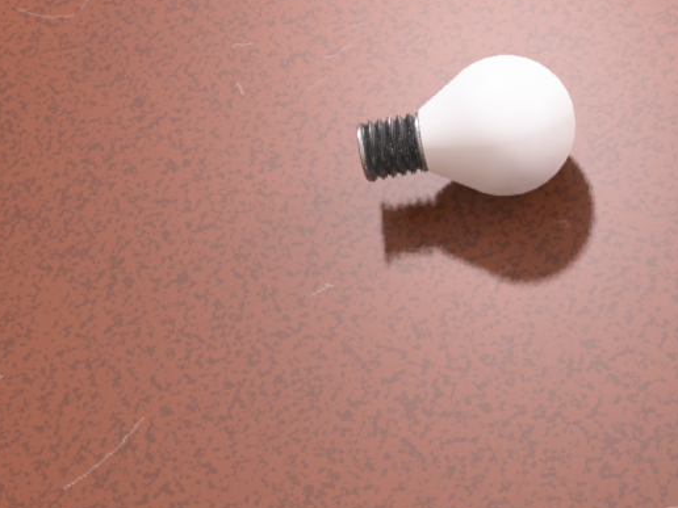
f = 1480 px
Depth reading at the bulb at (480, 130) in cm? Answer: 31.2 centimeters
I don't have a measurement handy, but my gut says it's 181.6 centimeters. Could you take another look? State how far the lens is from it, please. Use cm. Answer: 31.2 centimeters
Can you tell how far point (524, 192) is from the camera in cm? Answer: 32.3 centimeters
